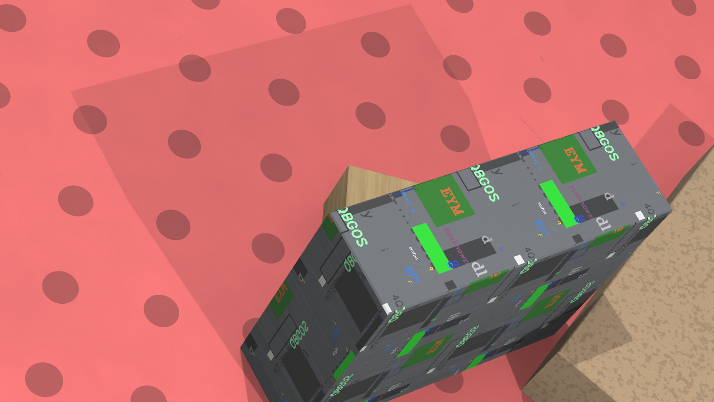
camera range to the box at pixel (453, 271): 86.7 cm
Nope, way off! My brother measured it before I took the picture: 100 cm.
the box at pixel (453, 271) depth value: 100 cm
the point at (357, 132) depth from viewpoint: 124.7 cm
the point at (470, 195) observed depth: 103.3 cm
